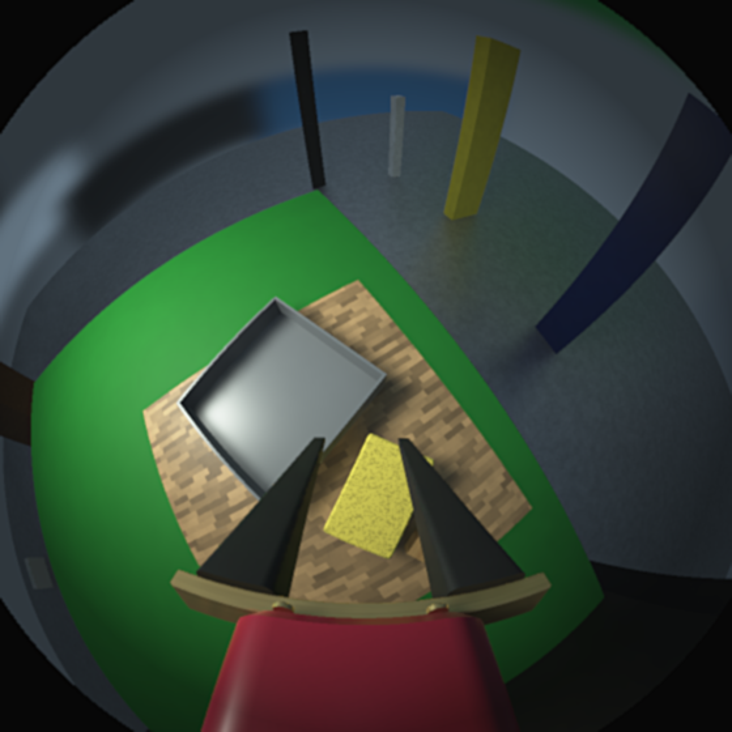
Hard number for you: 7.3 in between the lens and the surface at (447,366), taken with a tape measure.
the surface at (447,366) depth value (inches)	7.3
